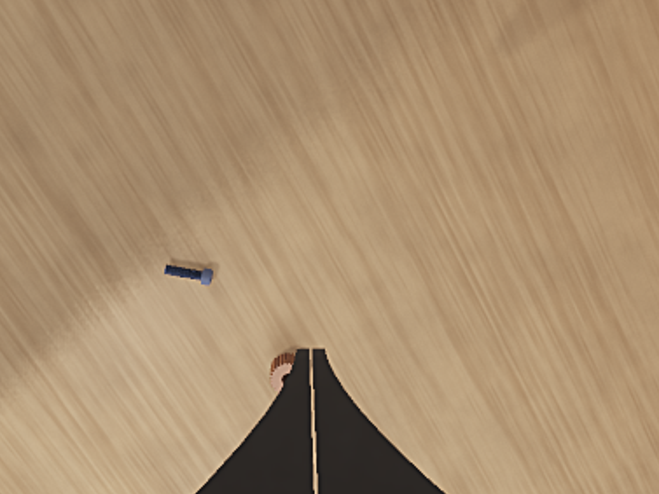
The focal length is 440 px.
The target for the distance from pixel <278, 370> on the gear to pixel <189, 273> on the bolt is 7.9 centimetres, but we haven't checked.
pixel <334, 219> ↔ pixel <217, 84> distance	12.8 centimetres
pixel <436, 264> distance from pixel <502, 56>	15.7 centimetres
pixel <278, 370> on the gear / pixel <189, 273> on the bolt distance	9.9 centimetres
